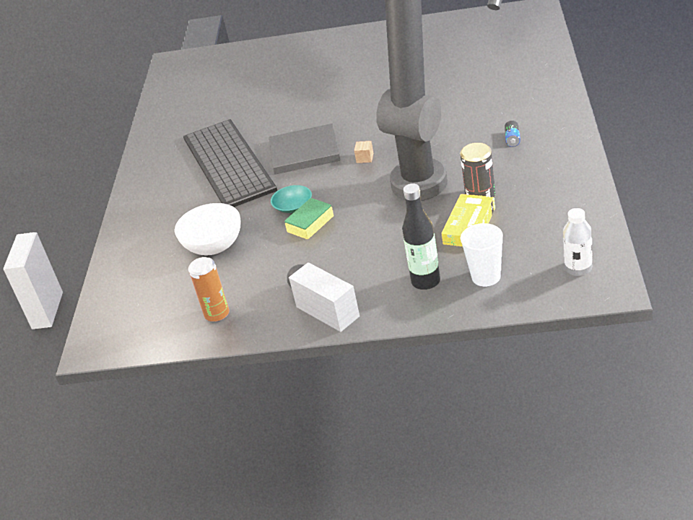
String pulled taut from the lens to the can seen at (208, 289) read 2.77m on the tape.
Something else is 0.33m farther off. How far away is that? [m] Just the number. 3.1
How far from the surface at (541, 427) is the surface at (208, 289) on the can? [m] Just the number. 1.56
